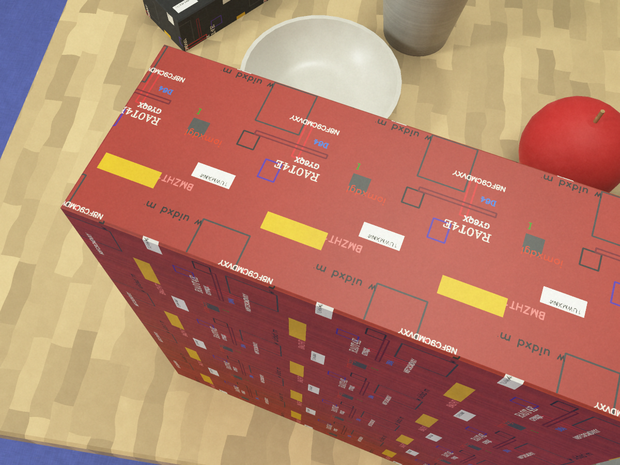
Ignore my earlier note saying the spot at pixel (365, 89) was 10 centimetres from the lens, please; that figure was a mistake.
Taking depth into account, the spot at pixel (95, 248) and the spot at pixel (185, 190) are 4.2 centimetres apart.
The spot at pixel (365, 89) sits 45.2 centimetres from the camera.
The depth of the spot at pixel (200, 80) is 20.2 centimetres.
